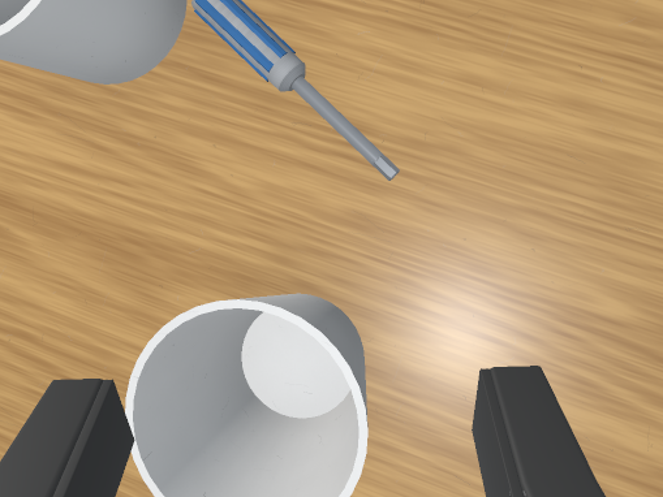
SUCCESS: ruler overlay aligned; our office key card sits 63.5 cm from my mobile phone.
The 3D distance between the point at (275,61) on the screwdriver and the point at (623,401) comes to 20.8 cm.
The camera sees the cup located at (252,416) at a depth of 27.4 cm.
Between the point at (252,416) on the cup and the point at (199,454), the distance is 3.7 cm.
